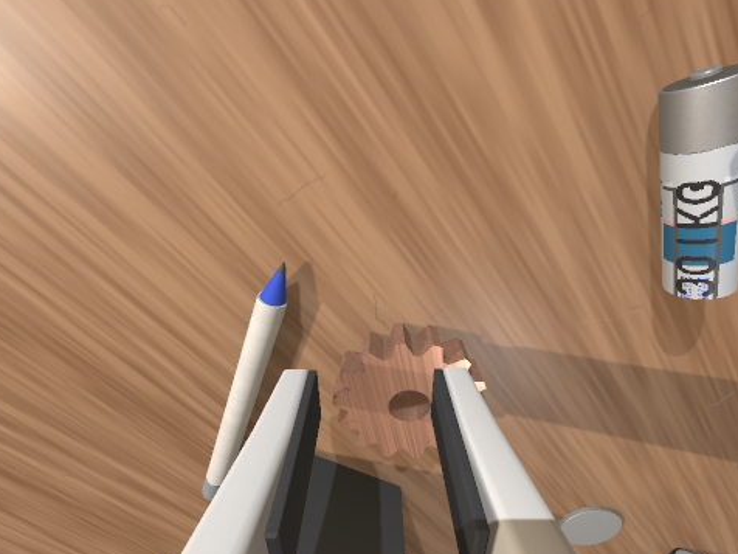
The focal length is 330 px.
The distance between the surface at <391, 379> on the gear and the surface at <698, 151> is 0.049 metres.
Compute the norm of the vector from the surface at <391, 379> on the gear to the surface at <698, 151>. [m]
0.049 metres

